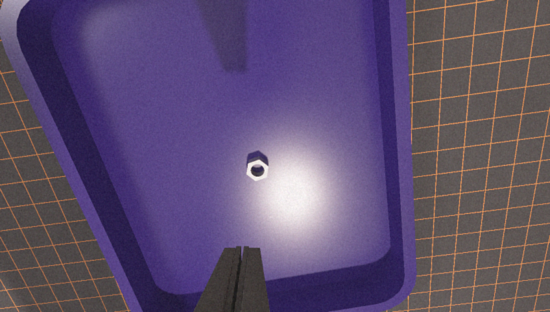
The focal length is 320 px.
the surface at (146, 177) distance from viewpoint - 208 millimeters
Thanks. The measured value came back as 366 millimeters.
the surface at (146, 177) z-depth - 366 millimeters
